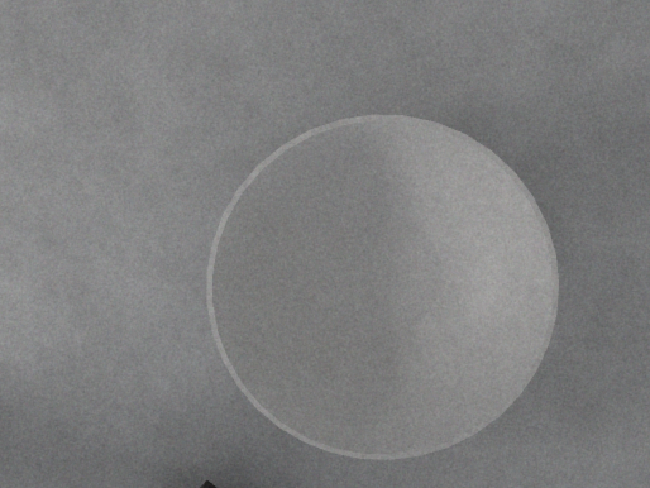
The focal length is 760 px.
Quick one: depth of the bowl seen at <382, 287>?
17.6 in
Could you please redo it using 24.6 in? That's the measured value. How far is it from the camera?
24.6 in
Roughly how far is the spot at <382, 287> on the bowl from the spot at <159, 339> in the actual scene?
7.6 in
